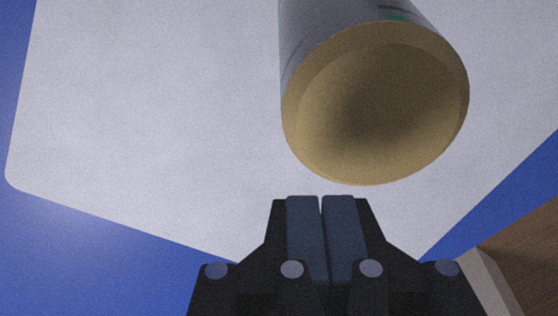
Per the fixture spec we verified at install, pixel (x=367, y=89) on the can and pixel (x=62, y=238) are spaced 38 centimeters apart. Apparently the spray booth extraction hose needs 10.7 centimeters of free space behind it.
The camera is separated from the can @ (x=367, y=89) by 13.7 centimeters.
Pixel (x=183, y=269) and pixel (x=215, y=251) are 4.8 centimeters apart.
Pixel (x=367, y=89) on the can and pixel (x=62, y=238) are 38 centimeters apart.
